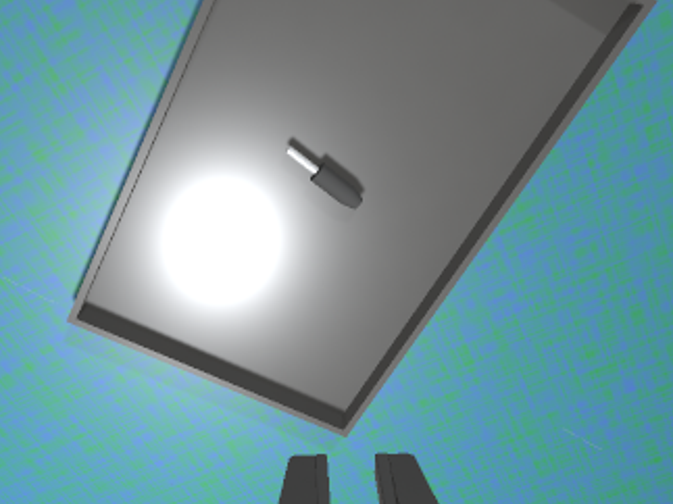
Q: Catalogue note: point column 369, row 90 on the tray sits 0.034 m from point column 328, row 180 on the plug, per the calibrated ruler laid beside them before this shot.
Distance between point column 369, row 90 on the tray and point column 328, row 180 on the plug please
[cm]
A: 3.4 cm
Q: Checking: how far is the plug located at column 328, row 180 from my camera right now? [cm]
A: 23.7 cm from the camera.
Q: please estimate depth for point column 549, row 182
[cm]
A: The camera is 25.3 cm from point column 549, row 182.
